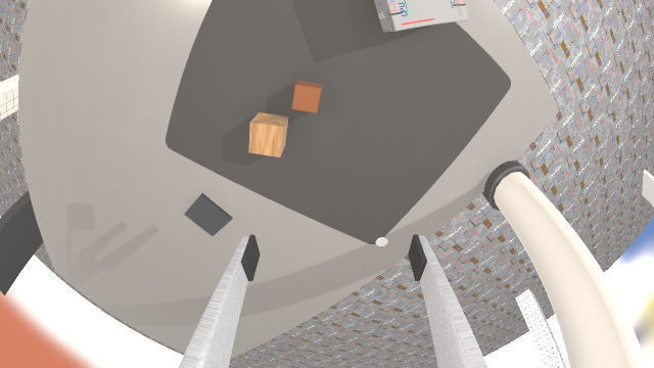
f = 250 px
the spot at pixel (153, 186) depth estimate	38 cm.
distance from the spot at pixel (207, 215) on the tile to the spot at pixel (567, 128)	167 cm.
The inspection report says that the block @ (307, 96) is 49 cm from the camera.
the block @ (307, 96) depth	49 cm.
